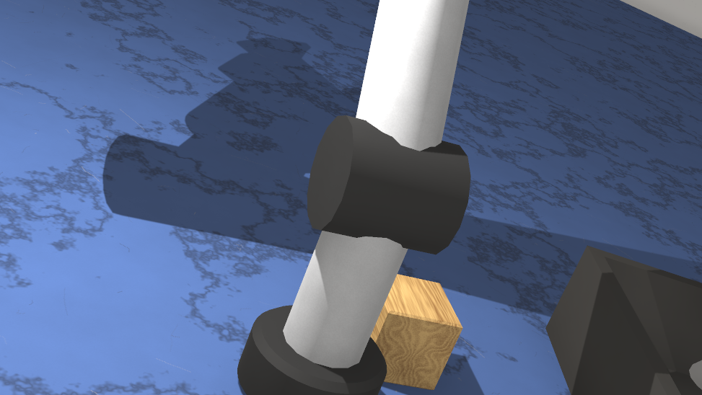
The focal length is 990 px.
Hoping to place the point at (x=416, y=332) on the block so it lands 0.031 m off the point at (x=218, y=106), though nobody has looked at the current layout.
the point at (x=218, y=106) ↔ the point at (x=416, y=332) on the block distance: 0.41 m
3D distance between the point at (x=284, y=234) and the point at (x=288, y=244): 0.015 m
